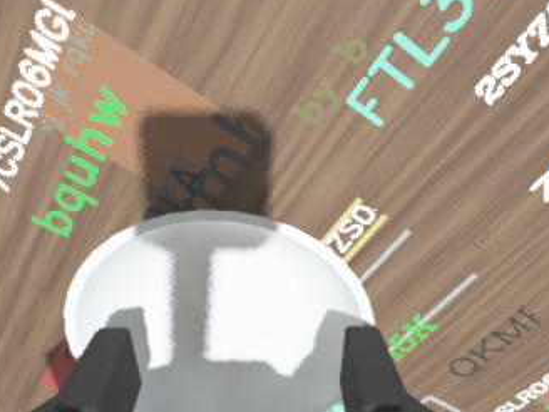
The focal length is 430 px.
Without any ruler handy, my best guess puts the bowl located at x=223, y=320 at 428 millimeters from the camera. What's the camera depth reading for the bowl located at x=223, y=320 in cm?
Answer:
Roughly 15.1 cm
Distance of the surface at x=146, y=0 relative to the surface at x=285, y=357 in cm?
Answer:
Roughly 11.9 cm
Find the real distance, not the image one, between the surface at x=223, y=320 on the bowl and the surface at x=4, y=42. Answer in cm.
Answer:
Roughly 10.2 cm
